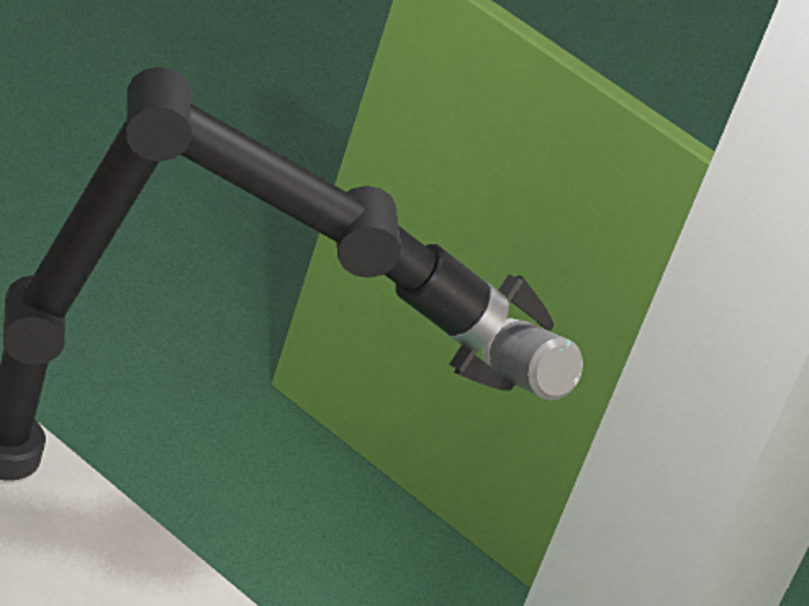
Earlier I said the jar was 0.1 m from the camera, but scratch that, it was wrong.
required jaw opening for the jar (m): 0.06
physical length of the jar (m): 0.09
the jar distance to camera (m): 2.67
